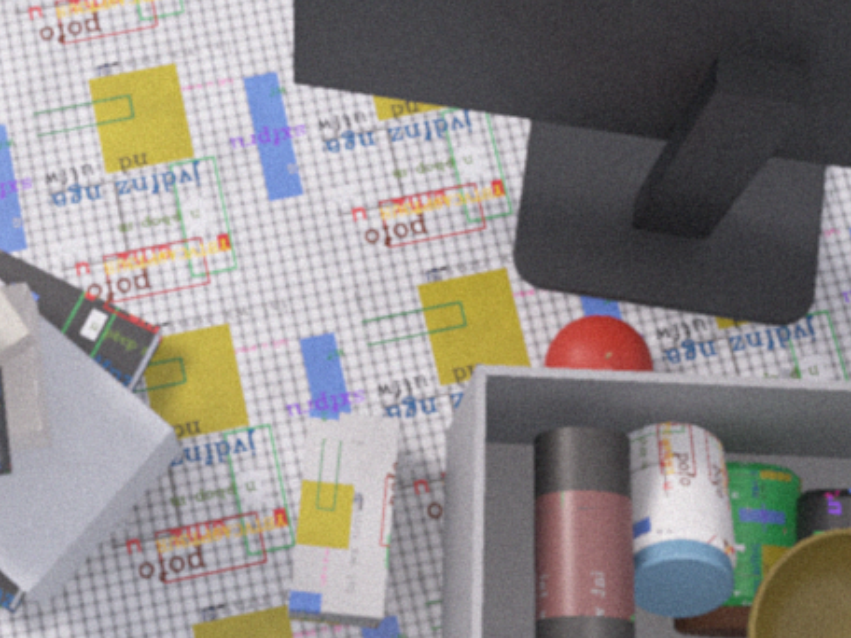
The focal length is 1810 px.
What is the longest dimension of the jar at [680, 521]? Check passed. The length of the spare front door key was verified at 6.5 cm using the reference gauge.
12.3 cm
